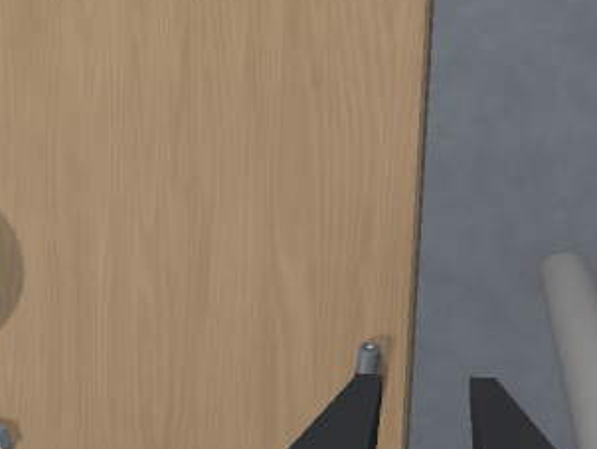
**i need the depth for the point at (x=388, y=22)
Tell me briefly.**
I'd estimate 12.2 inches.

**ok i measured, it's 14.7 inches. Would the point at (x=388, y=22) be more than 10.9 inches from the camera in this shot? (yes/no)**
yes

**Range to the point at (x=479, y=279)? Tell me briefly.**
62.6 inches from the camera.

